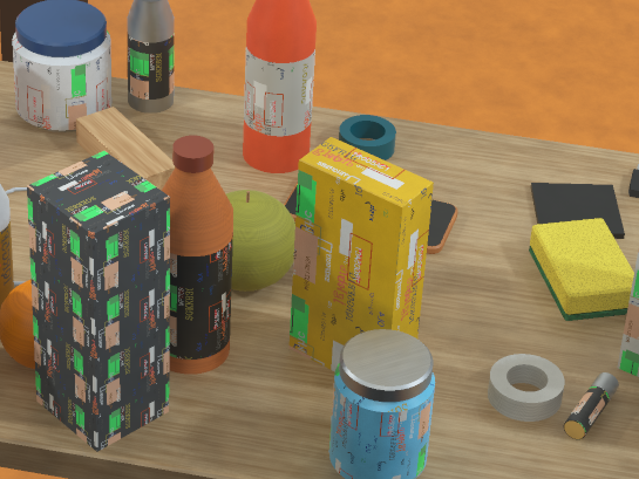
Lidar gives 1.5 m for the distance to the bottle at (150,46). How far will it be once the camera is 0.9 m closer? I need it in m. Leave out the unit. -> 0.6
